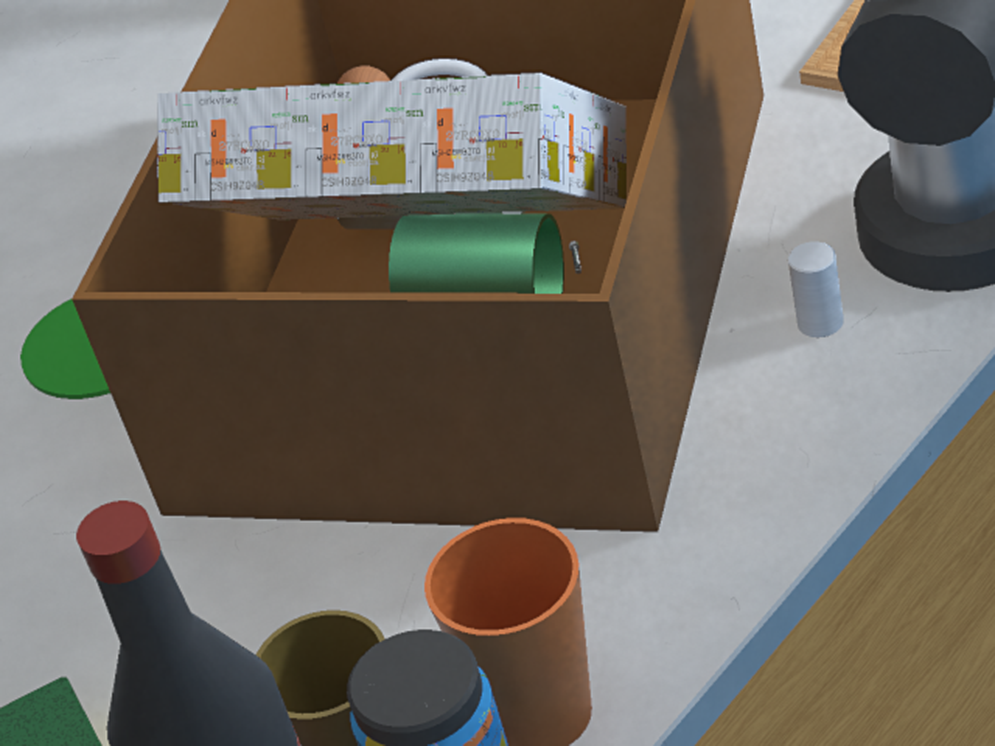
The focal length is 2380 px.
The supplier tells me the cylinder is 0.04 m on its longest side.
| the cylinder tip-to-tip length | 0.04 m |
